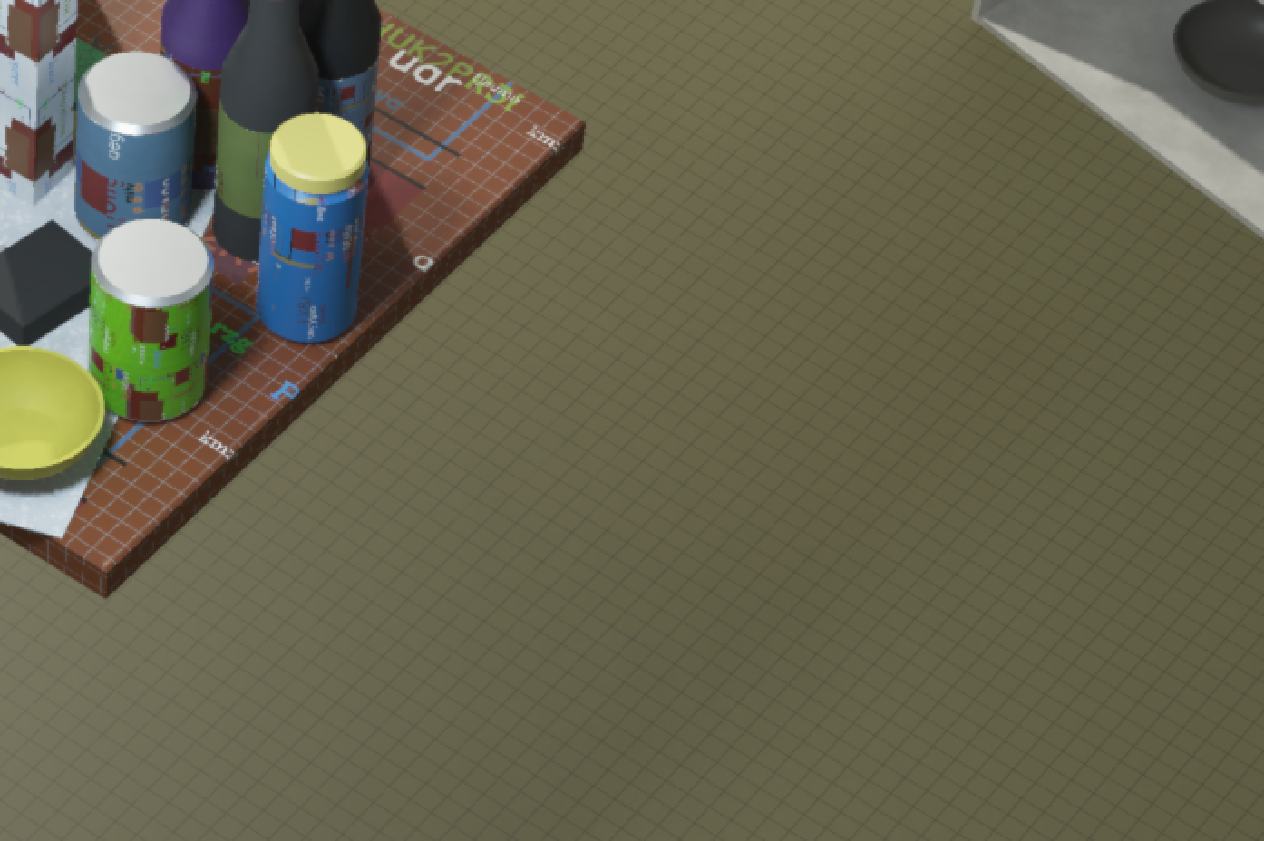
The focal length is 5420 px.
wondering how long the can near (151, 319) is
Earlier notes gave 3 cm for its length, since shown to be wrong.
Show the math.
Distance from the camera ≈ 329.9 cm
Endpoints: (146, 421), (154, 220)
Size in pixels = √((154 − 146)² + (421 − 220)²) = 201 px
True size = distance from the camera × size in pixels ÷ focal length = 329.9 × 201 ÷ 5420 = 12.2 cm
